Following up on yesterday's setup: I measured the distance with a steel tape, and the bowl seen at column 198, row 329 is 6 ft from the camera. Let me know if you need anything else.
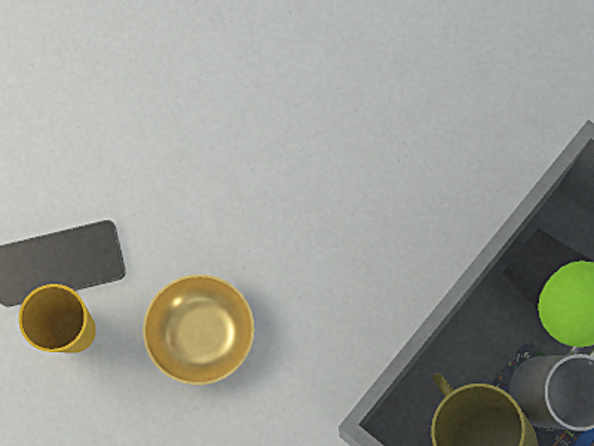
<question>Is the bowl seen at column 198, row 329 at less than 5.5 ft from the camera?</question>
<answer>no</answer>
